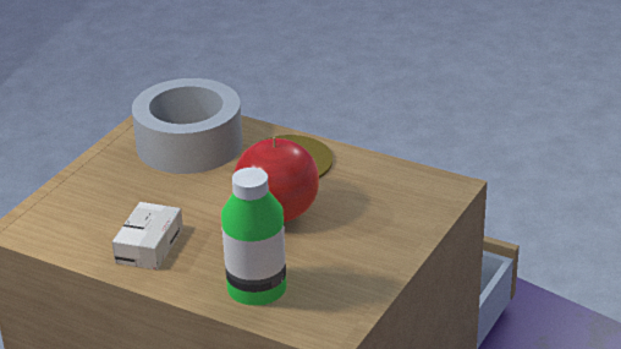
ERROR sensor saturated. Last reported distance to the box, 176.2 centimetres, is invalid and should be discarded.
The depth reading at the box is 121.2 centimetres.
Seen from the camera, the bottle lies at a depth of 112.6 centimetres.
